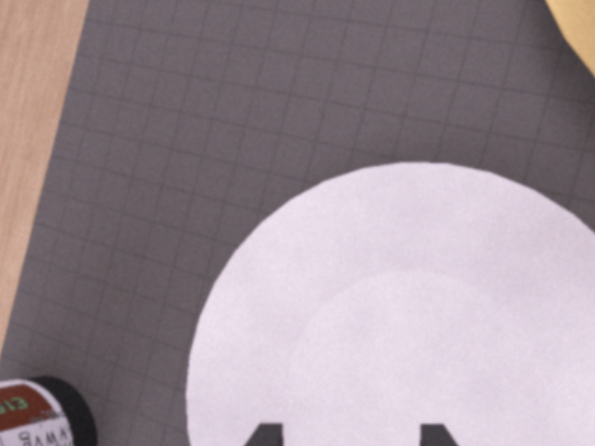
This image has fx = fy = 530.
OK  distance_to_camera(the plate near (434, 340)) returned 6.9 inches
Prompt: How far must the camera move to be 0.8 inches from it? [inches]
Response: That would be 6.1 inches.

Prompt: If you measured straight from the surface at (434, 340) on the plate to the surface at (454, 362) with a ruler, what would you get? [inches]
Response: Straight line: 0.4 inches.

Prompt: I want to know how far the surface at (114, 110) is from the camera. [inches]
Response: That's 9.7 inches.

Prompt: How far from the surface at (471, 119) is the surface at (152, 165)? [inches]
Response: It comes to 5.2 inches.

